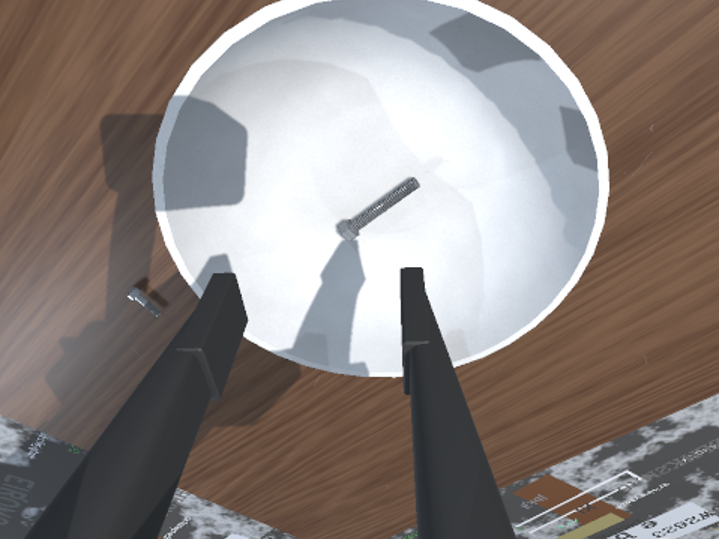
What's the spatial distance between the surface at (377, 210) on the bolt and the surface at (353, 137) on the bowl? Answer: Somewhere around 1.2 inches.
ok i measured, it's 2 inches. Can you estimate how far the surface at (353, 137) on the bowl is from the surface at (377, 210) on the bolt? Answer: You said it's 2 inches.
